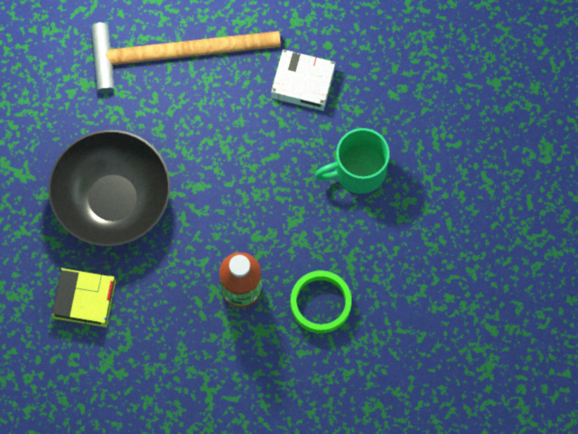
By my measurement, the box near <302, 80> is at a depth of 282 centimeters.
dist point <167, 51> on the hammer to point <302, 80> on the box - 22 centimeters
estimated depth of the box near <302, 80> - 282 centimeters
